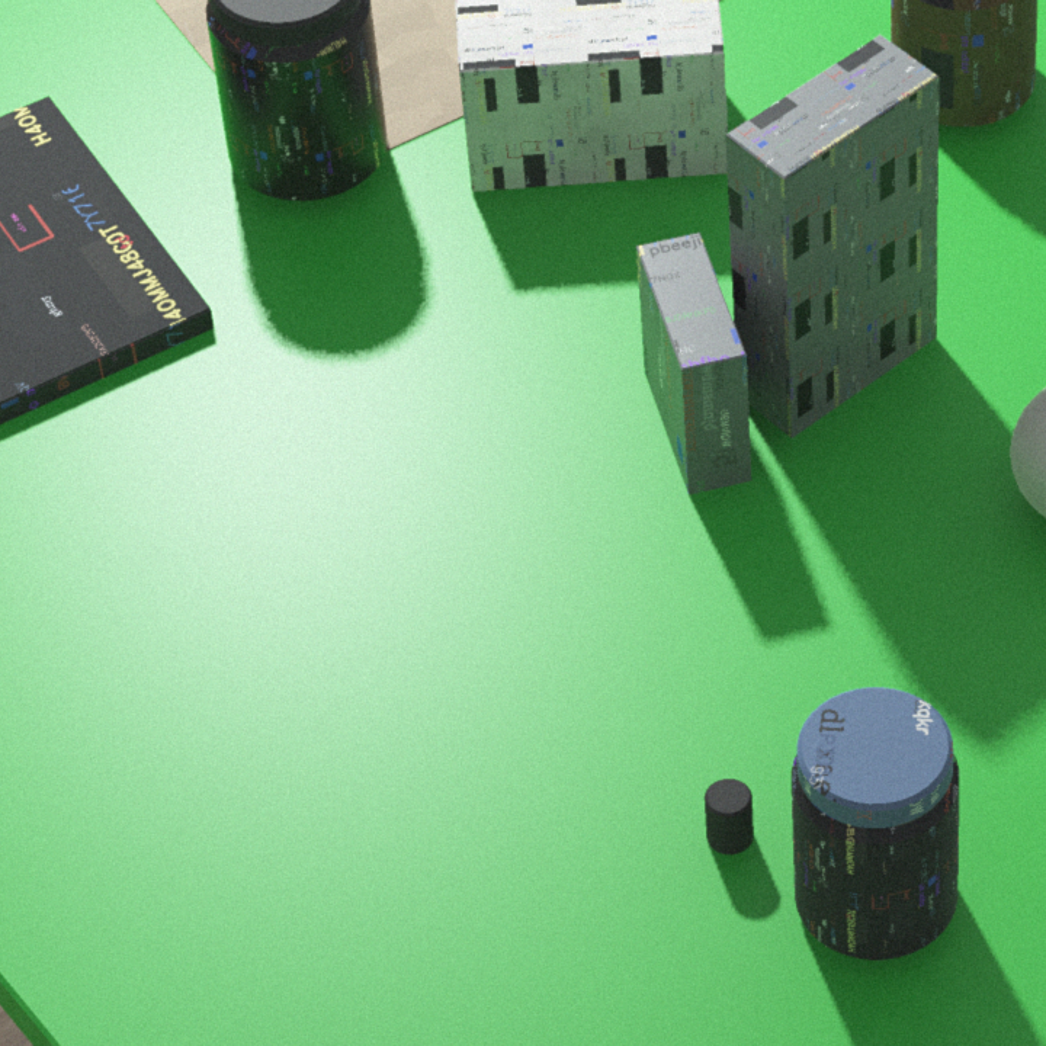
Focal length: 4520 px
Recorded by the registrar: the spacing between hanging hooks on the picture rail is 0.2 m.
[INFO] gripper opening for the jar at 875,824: 0.06 m
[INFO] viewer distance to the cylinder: 1.83 m
